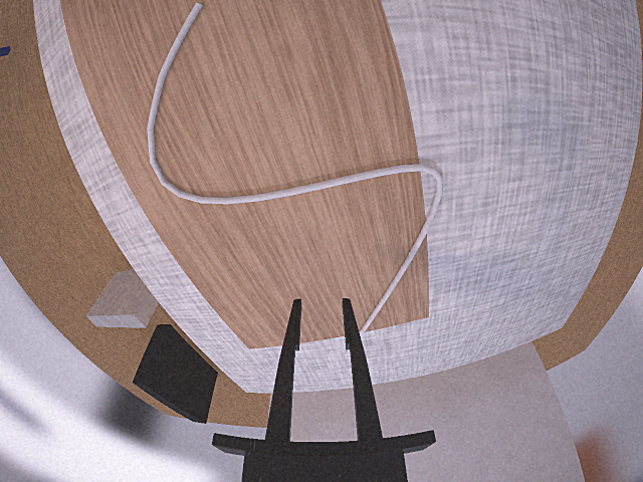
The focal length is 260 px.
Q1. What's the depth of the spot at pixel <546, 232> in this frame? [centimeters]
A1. 23.3

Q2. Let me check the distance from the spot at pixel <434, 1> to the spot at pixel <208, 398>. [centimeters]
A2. 288.4

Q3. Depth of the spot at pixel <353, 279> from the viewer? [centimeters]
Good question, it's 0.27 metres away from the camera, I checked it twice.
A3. 27

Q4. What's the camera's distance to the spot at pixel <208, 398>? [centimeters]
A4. 210.1

